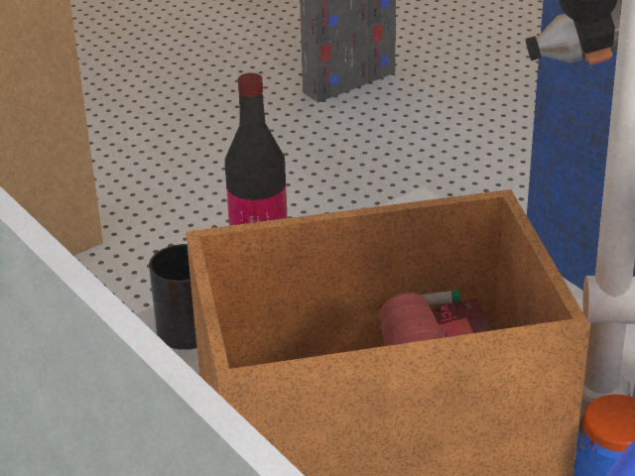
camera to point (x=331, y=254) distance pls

approx. 62.7 inches

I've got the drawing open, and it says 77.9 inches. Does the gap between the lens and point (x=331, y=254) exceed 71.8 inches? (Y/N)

Y

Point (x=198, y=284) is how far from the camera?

approx. 71.9 inches

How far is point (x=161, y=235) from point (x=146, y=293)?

approx. 10.5 inches

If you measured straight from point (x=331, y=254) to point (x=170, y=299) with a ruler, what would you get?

approx. 10.9 inches

